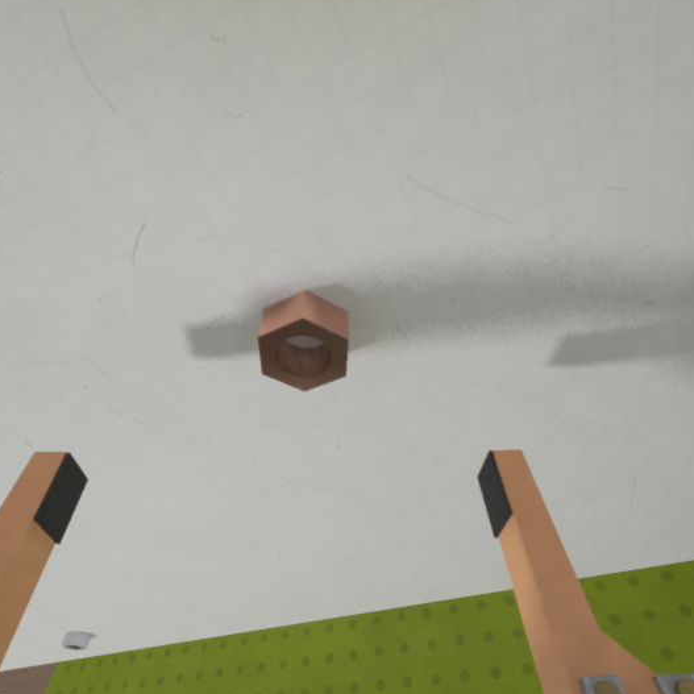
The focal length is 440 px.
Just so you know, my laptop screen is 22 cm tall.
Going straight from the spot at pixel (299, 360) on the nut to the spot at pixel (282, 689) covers 61 cm.
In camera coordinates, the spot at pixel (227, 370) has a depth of 15 cm.
